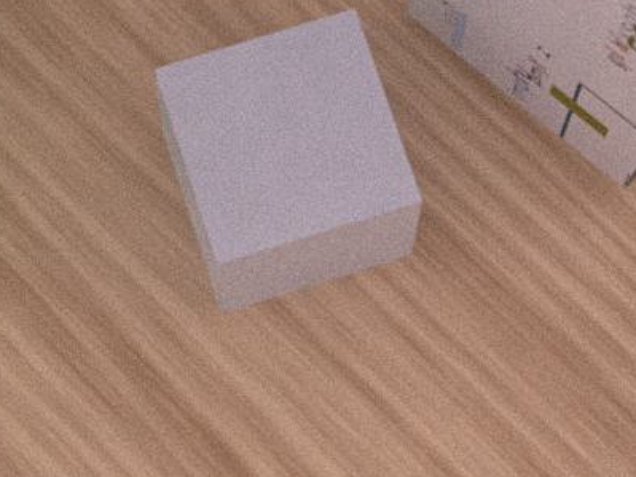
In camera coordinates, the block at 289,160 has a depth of 0.557 m.
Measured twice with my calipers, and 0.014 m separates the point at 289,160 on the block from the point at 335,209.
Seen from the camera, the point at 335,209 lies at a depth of 0.534 m.
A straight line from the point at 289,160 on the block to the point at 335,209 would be 0.014 m long.
